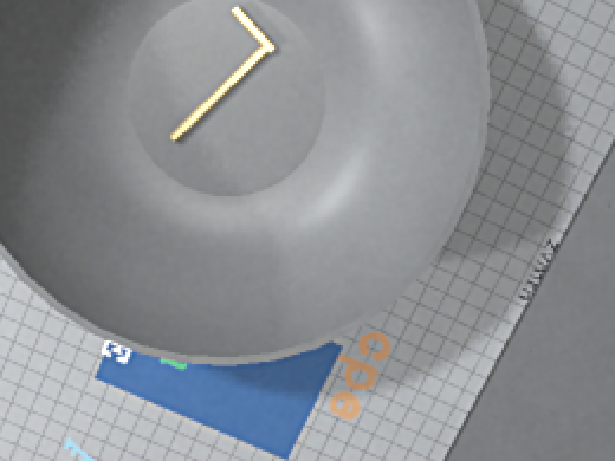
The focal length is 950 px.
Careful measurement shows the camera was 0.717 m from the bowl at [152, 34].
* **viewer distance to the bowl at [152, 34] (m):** 0.717
